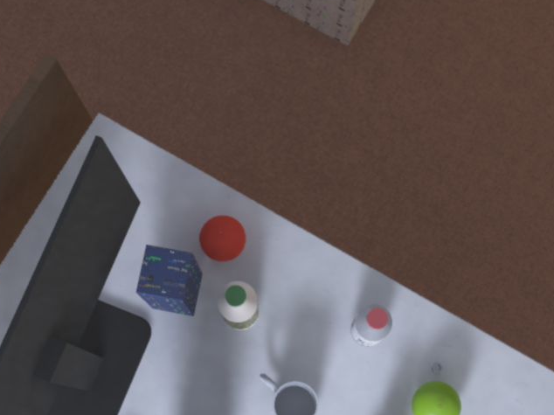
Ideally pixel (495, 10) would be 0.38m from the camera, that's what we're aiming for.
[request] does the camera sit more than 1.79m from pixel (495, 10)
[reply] yes
